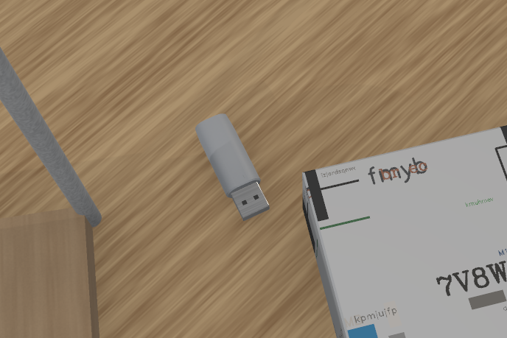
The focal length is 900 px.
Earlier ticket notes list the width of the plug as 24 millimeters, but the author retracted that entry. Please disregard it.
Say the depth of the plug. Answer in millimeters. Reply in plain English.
Around 370 millimeters.

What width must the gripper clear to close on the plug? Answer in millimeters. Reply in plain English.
Approximately 15 millimeters.

